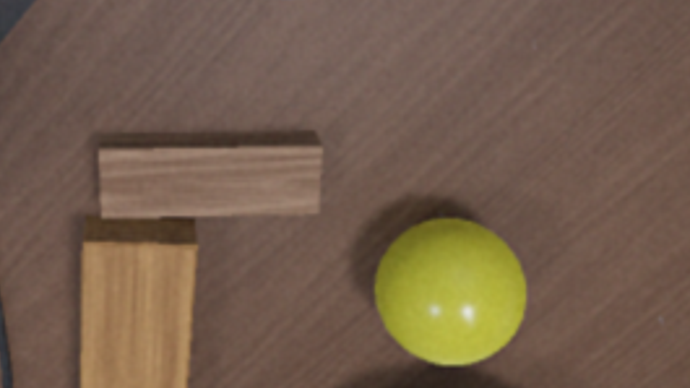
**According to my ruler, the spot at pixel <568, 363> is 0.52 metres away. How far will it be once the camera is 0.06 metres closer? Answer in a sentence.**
Going by the figure you gave, it's 0.46 metres.

